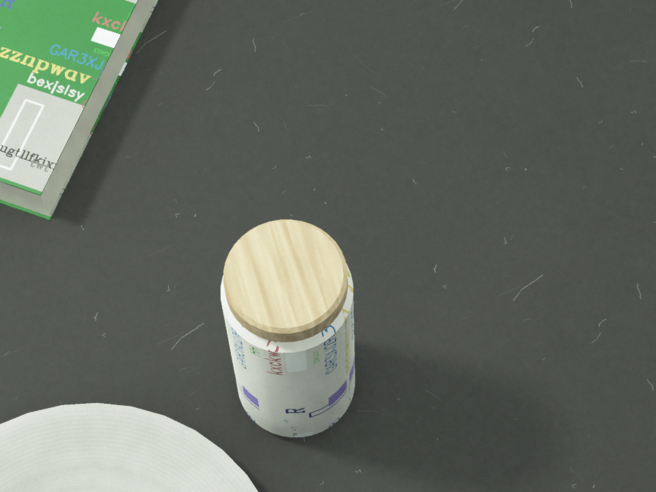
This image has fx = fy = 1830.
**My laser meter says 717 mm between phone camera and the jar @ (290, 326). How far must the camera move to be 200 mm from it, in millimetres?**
517

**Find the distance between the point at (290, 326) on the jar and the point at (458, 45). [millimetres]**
251

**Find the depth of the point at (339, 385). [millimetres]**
791

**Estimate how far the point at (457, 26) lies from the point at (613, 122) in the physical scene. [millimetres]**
93

